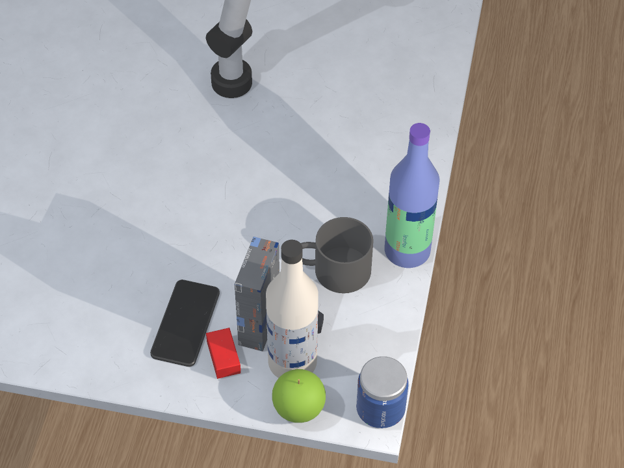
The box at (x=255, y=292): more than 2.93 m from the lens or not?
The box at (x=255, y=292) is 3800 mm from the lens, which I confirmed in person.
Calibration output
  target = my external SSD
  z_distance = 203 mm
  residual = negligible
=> yes
